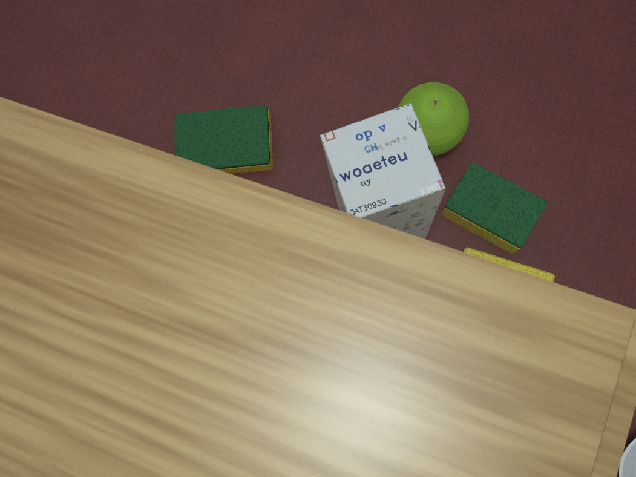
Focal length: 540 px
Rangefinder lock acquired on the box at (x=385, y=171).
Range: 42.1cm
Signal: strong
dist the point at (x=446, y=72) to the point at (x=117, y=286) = 54.1cm
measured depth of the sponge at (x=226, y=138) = 64.6cm
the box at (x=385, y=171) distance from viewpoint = 42.1cm
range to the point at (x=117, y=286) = 23.4cm
